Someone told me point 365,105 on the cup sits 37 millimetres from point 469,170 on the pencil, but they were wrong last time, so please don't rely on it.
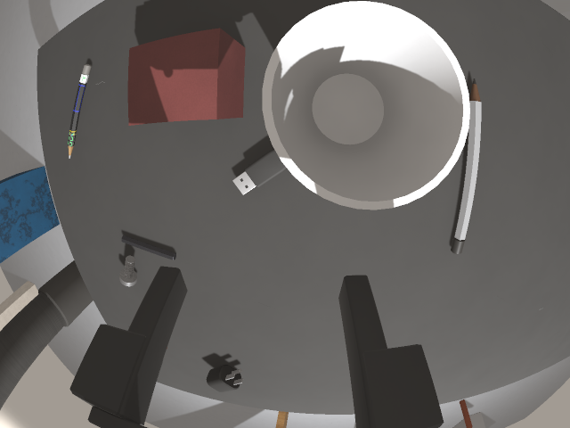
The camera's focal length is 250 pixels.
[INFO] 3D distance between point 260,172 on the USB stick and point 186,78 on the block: 71 millimetres
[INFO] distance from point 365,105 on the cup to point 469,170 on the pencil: 83 millimetres
